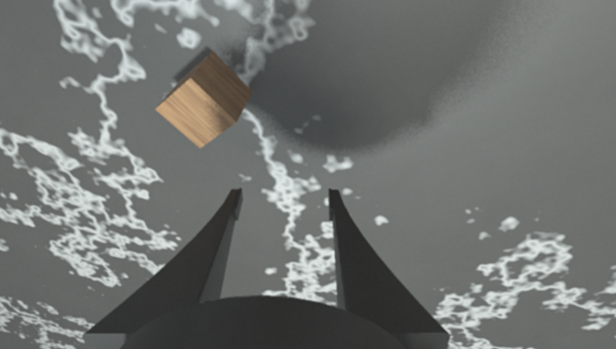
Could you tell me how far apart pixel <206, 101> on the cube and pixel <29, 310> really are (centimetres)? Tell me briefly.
Roughly 44.5 centimetres.
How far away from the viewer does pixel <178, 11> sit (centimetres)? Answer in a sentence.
Its depth is about 19.9 centimetres.
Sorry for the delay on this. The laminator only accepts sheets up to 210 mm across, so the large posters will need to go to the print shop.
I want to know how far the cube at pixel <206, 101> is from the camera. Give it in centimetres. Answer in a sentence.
I'd say 19.6 centimetres.
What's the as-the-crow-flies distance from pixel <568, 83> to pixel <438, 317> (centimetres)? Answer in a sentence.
I get 23.5 centimetres.
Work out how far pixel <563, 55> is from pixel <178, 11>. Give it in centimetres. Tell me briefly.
roughly 19.2 centimetres
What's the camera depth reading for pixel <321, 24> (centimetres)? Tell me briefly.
Approximately 19.2 centimetres.
